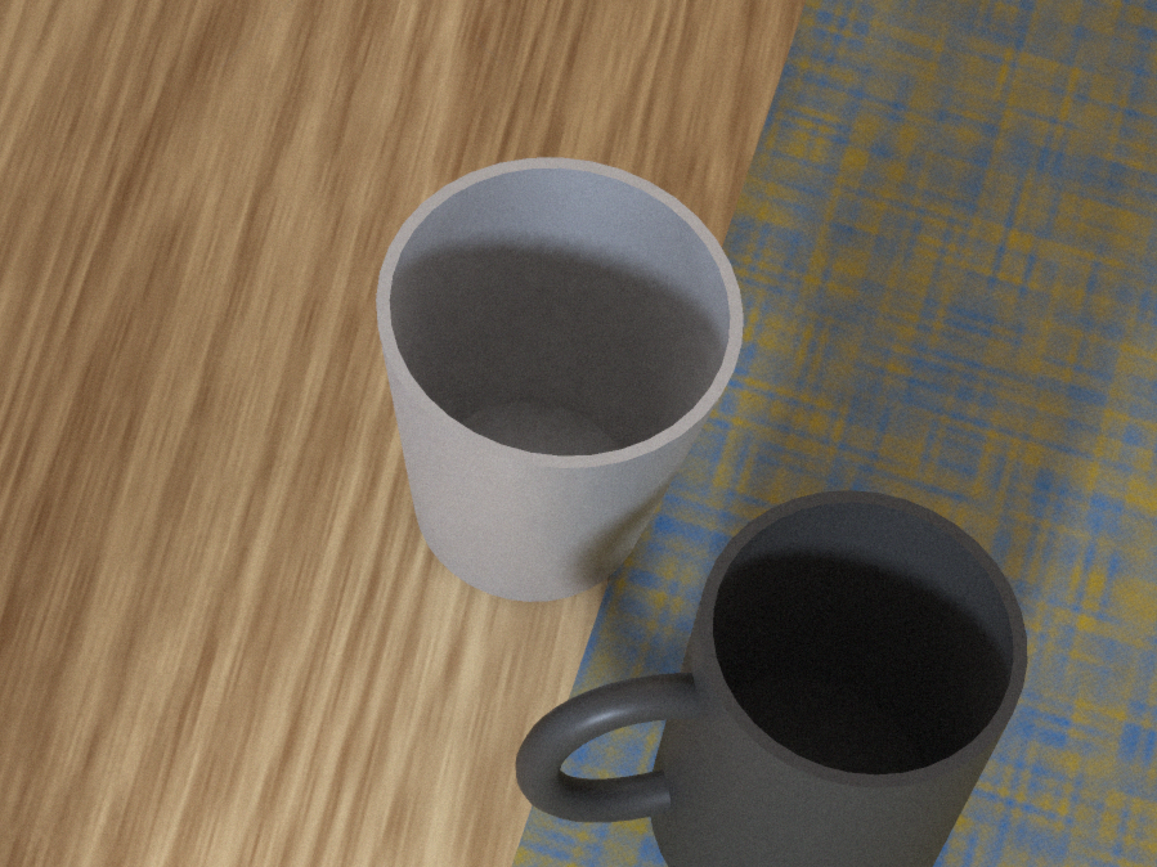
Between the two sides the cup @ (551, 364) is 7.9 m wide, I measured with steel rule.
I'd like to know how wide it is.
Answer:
That 7.9 m doesn't fit this picture. I'd estimate 7.9 cm.
